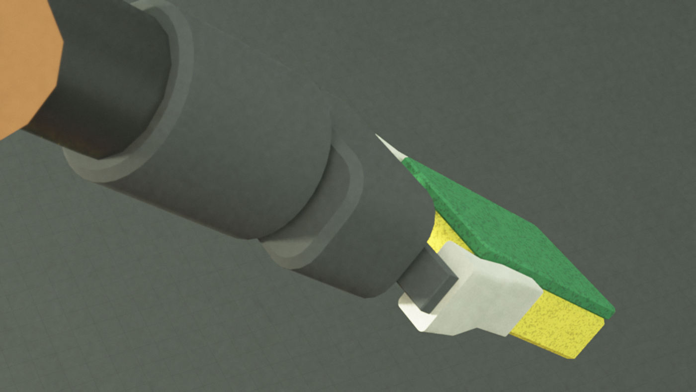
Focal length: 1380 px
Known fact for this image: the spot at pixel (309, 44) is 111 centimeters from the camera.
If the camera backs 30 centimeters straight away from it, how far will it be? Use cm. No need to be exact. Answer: 141 centimeters
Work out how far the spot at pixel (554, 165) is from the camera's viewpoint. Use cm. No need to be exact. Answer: Approximately 102 centimeters
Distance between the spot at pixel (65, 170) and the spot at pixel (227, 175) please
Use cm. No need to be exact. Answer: Approximately 63 centimeters
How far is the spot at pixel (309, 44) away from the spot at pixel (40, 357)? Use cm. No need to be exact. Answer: Approximately 38 centimeters
